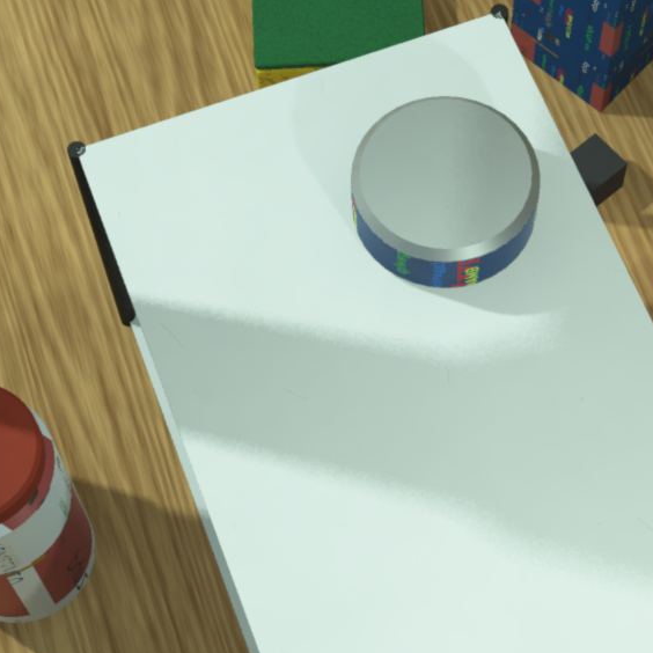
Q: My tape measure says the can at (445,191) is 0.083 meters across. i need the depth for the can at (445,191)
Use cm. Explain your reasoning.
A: Actual size = 8.3 cm (given)
Endpoints: (351, 192), (538, 192)
Size in the image = 538 - 351 = 187 px
Focal length ≈ 1870 px
Distance = focal length · actual size / size in the image = 1870 · 8.3 / 187 = 83.0 cm
